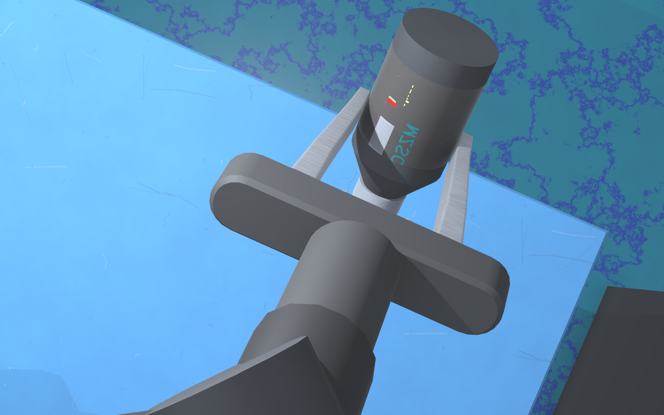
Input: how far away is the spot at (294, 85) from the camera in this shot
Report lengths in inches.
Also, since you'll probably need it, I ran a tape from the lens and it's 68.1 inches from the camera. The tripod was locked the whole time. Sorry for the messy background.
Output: 68.1 inches
